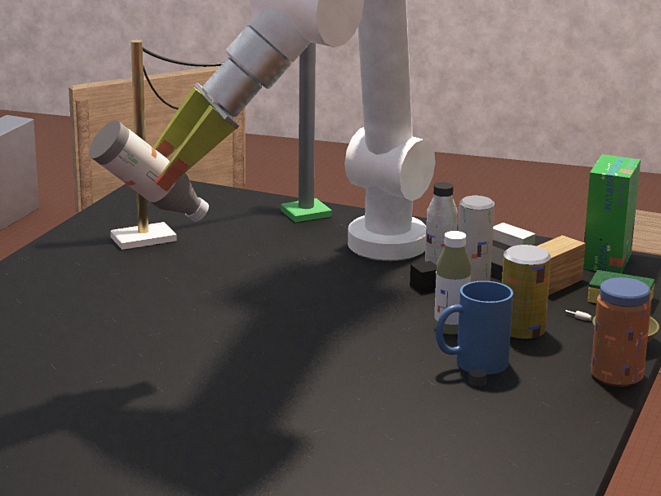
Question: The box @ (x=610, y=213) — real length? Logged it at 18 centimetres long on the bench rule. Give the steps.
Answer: Actual size ≈ 18.0 cm (from the question)
There's nothing to calculate: the length is 18.0 cm.
